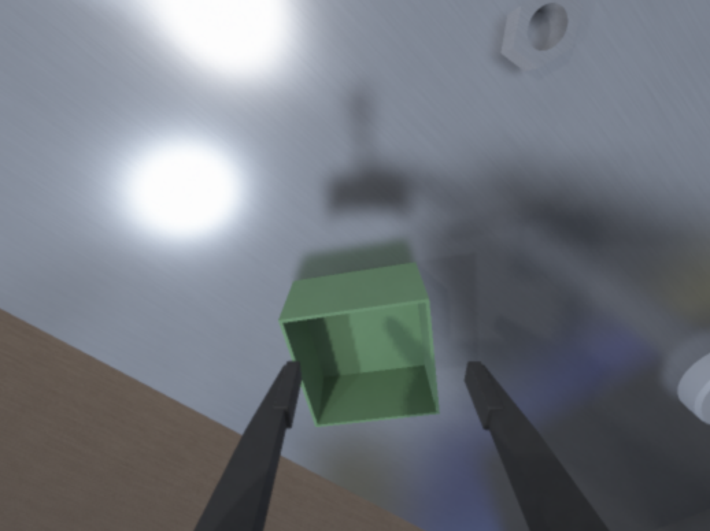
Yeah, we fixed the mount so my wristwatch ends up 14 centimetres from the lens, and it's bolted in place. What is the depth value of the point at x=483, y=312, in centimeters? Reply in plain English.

The depth at the point at x=483, y=312 is 27.1 cm.

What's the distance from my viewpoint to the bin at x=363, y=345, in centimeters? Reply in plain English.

The camera is separated from the bin at x=363, y=345 by 28.4 cm.

